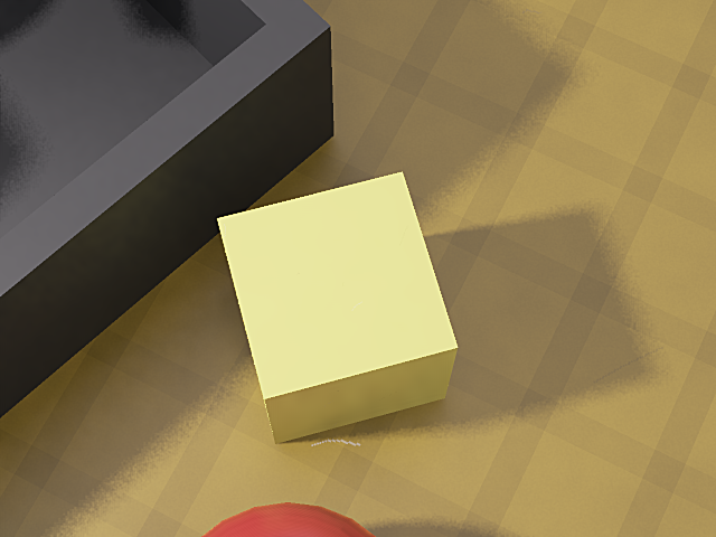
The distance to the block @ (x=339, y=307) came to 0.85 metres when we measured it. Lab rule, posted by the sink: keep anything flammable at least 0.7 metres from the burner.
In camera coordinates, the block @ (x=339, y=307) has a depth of 0.85 metres.
